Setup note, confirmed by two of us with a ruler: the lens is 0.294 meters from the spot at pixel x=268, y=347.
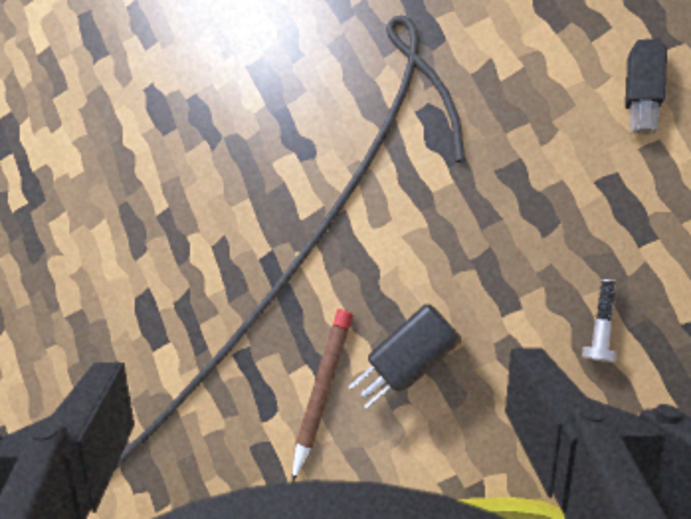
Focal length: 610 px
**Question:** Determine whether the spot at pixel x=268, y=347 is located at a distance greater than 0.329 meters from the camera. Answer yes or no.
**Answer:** no

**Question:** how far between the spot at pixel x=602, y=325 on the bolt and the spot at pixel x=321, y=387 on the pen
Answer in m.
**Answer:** 0.121 meters

